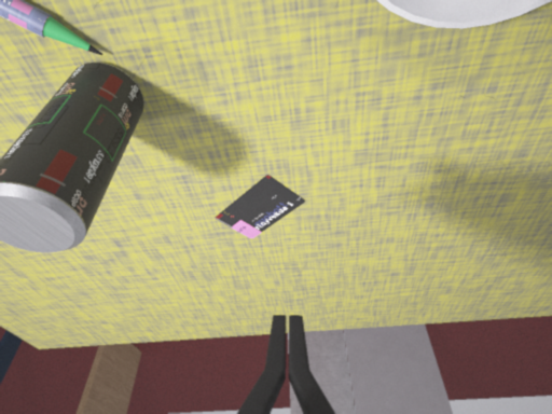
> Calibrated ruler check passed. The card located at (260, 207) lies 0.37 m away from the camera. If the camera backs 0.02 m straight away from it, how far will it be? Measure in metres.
0.39 m
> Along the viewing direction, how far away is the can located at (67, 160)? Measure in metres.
0.19 m
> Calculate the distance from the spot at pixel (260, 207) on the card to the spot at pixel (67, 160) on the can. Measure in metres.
0.21 m
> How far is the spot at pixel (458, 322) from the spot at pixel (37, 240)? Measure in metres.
2.88 m
